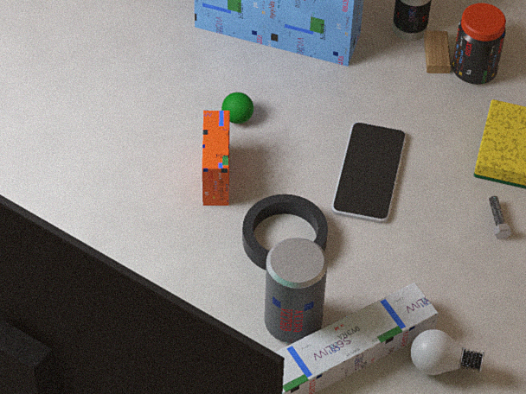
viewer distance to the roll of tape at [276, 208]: 1.83 m
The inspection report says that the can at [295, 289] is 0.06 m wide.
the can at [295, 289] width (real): 0.06 m
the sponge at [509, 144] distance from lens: 1.81 m
